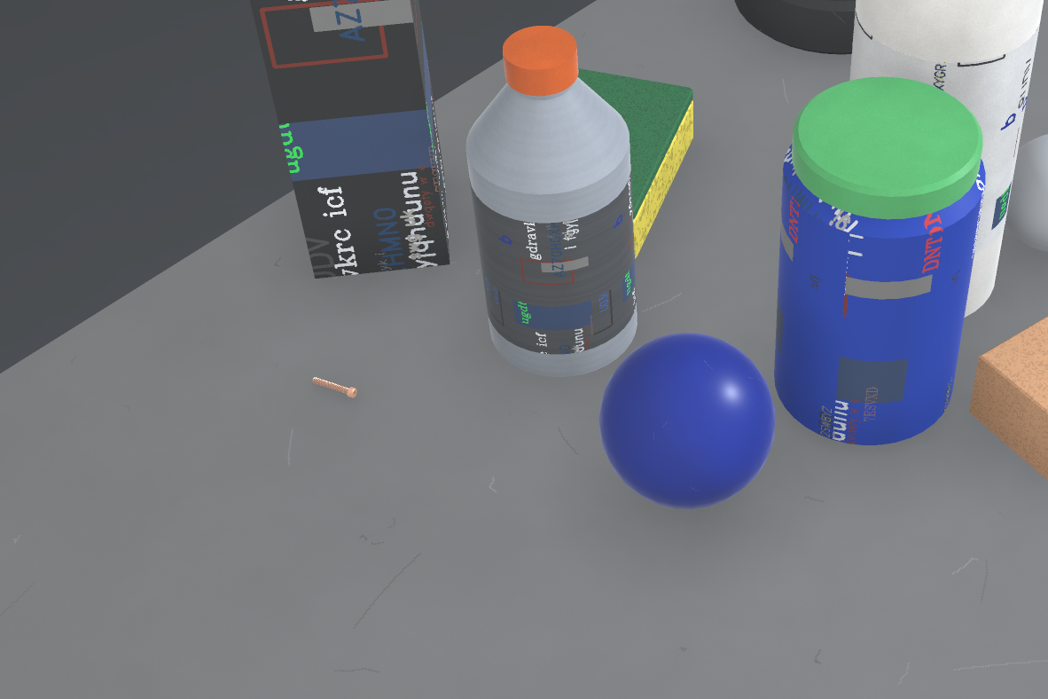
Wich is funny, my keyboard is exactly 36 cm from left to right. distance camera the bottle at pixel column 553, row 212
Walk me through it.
True size ≈ 6.7 cm
Edge pixels: (473, 205), (631, 196)
Size in pixels = √((631 − 473)² + (205 − 196)²) = 158 px
Focal length ≈ 1660 px
Distance from the camera = focal length × true size / size in pixels = 1660 × 6.7 / 158 = 70.4 cm
